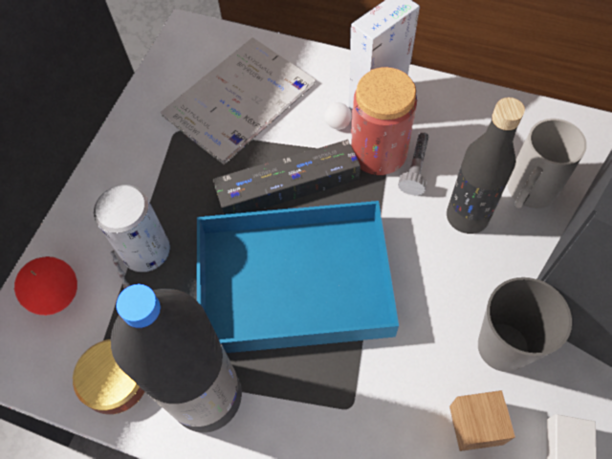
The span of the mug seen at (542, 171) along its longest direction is 12 cm.
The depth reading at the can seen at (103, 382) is 74 cm.
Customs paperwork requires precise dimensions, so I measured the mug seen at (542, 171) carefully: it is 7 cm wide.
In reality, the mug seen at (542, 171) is 7 cm wide.
